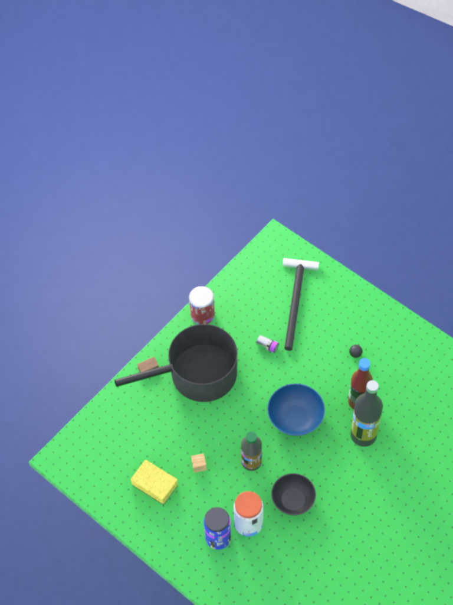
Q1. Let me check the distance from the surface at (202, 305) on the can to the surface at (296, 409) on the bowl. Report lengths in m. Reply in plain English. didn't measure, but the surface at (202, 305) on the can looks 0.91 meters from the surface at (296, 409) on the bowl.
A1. The vector from the surface at (202, 305) on the can to the surface at (296, 409) on the bowl has a length of 0.41 meters.

